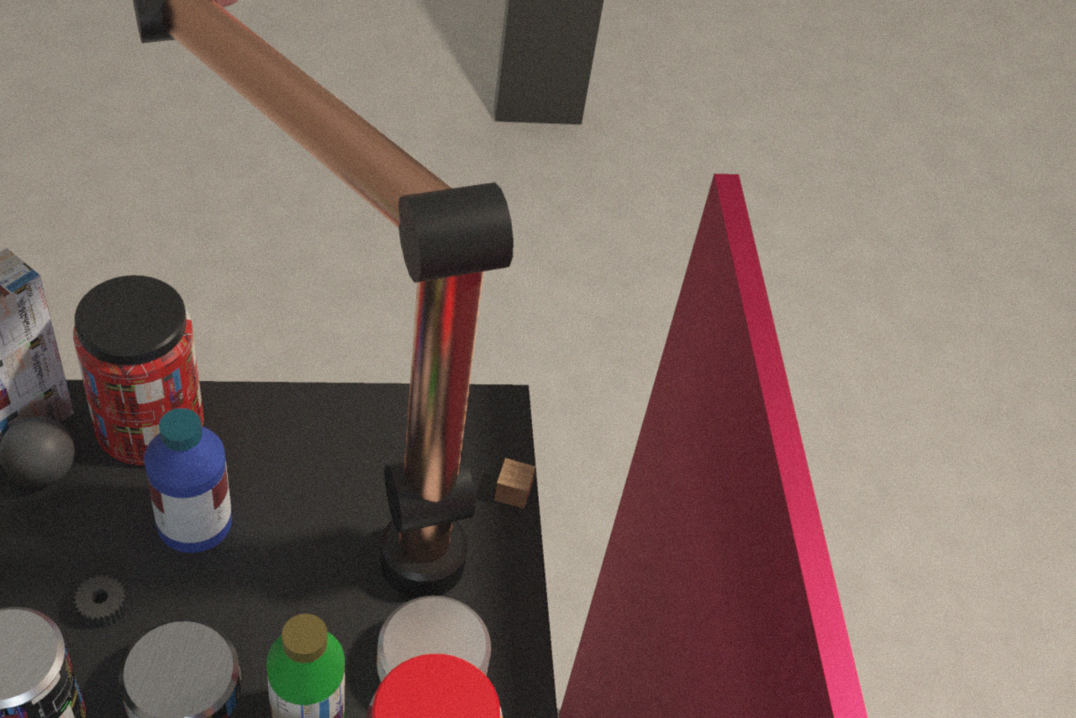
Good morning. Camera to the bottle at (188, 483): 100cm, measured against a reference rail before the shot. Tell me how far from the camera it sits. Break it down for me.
Depth ≈ 100.0 cm, as given
So the depth is 100.0 cm.
